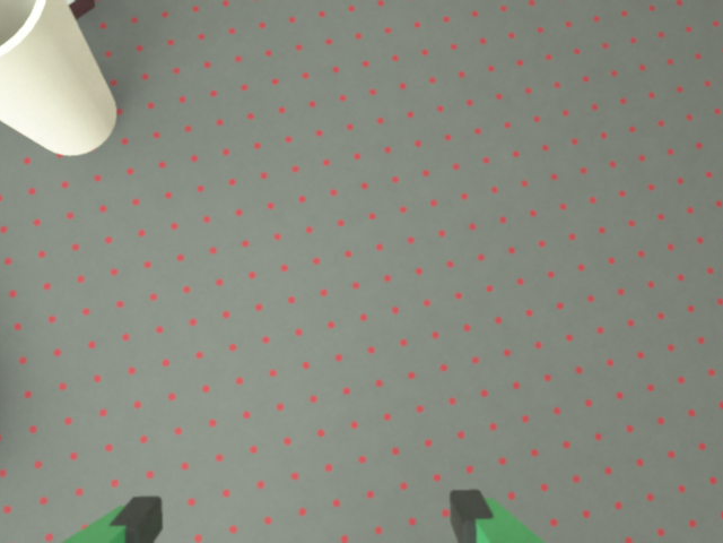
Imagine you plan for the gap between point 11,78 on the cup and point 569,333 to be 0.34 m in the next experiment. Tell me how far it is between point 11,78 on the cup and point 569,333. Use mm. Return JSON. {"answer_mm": 291}
